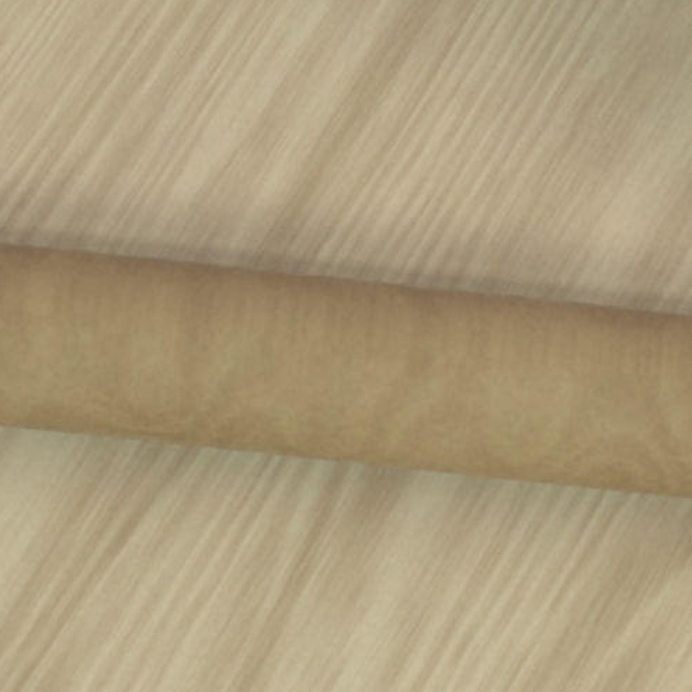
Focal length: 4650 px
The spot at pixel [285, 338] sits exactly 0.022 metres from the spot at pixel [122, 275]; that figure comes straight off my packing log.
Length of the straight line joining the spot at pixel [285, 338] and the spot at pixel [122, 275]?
0.022 metres
